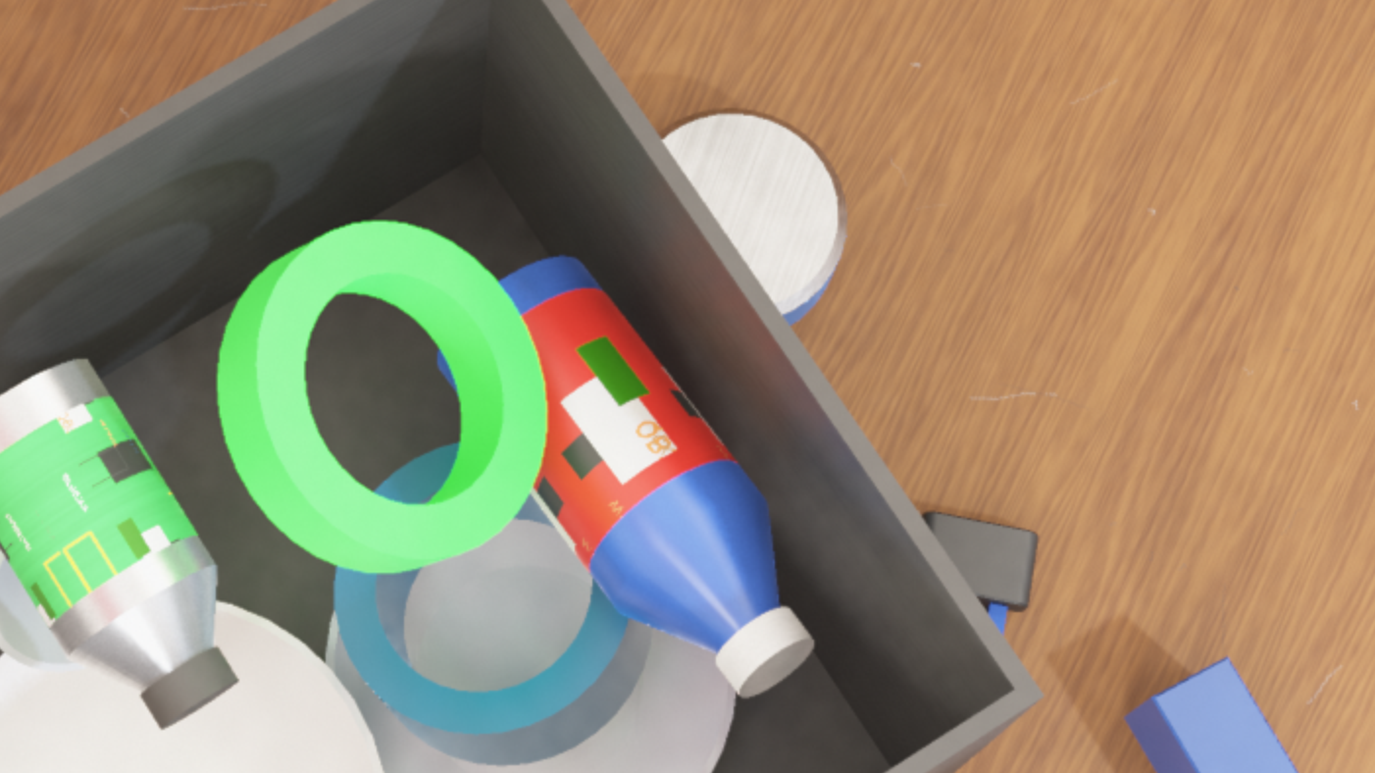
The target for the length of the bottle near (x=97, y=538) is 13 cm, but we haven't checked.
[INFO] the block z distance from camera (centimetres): 109.7
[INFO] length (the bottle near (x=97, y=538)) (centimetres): 11.8
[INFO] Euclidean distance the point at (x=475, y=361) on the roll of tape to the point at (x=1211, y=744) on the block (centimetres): 30.1
